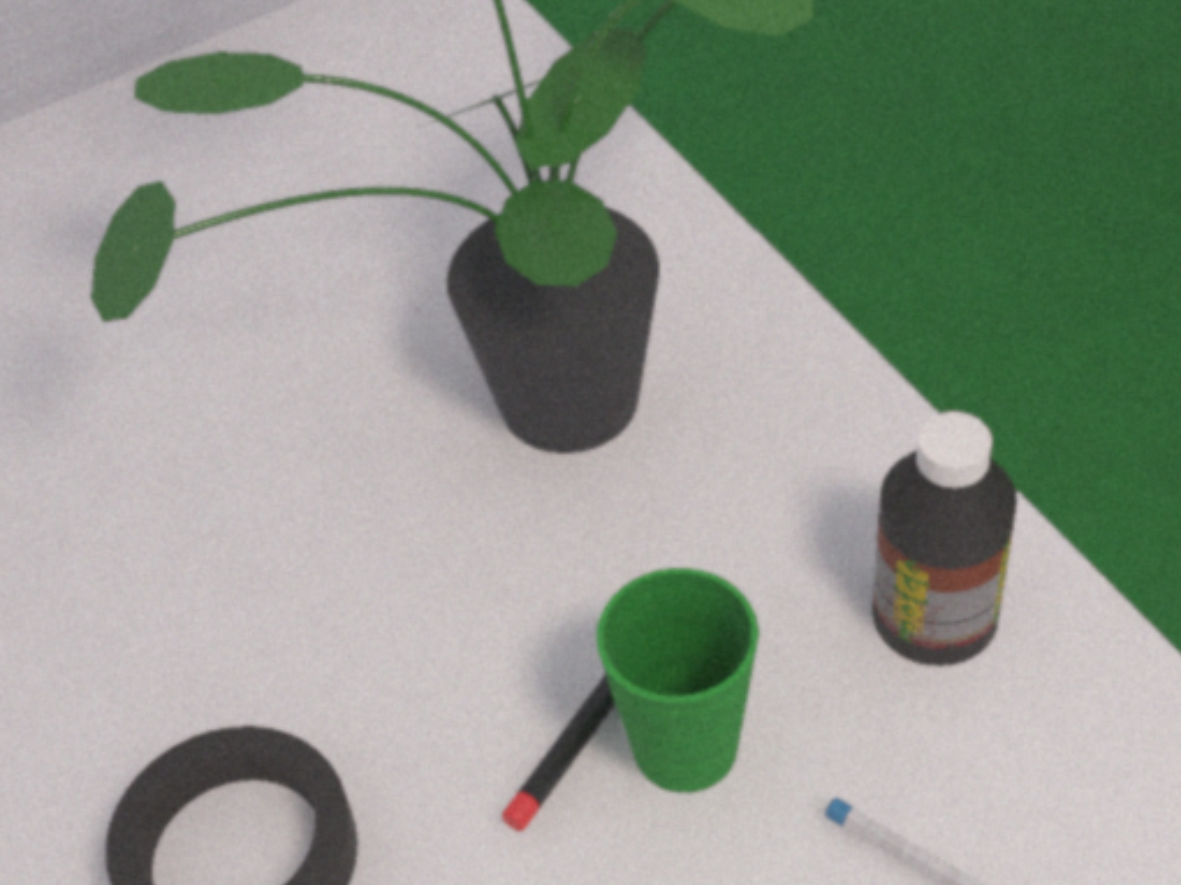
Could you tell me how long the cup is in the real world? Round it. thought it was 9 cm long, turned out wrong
10 cm
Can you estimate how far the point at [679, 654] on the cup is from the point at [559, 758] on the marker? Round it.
7 cm
